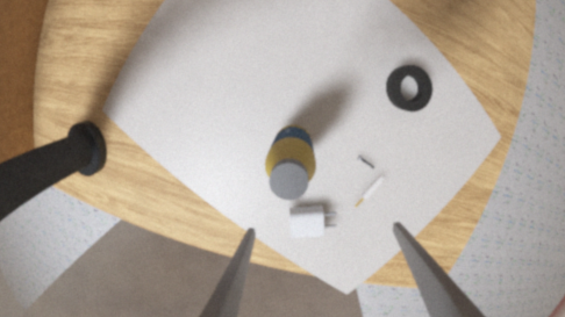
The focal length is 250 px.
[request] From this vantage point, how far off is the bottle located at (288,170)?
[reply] About 18.7 centimetres from the camera.
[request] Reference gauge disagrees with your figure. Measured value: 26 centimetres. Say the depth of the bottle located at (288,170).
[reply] The camera is 26 centimetres from the bottle located at (288,170).
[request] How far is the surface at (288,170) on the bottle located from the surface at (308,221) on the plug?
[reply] It comes to 21.2 centimetres.
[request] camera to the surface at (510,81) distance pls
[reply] It's 37 centimetres away.
